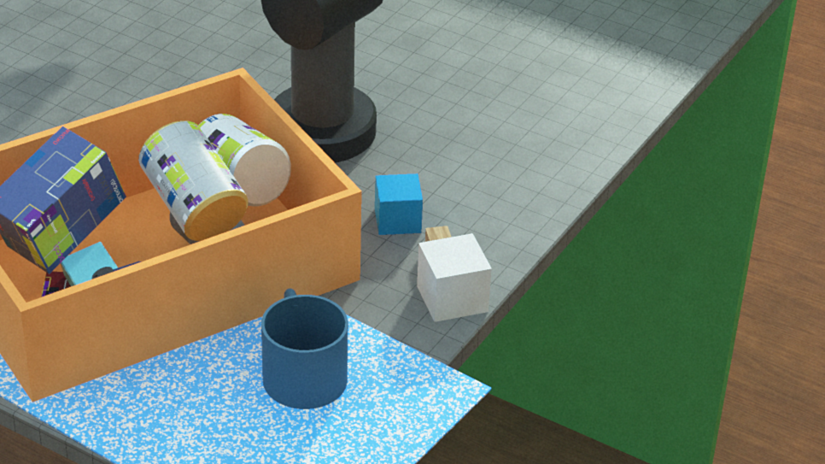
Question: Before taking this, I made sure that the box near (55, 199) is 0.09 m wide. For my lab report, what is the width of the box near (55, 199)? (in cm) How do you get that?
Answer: Real size = 9.0 cm (as stated)
Answer: 9.0 cm
